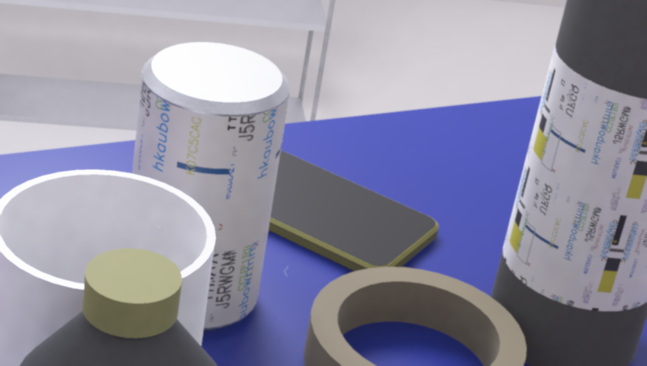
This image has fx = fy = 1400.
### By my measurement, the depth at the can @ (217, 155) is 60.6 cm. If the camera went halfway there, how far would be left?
30.3 cm

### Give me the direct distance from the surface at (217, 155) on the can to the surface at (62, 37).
220.5 cm

